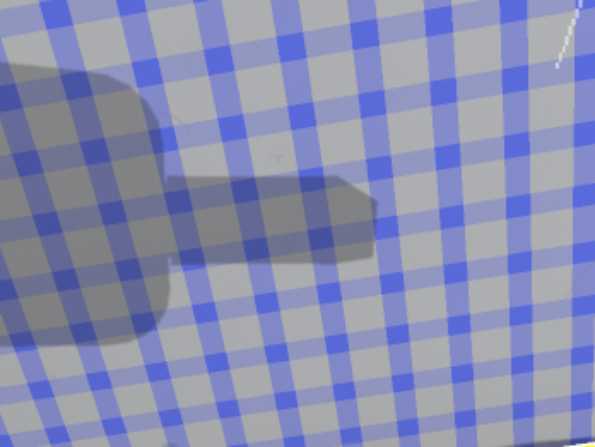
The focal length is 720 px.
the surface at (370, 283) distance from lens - 165 millimetres
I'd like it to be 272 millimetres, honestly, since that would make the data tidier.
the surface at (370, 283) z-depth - 165 millimetres
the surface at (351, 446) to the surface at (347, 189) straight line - 72 millimetres
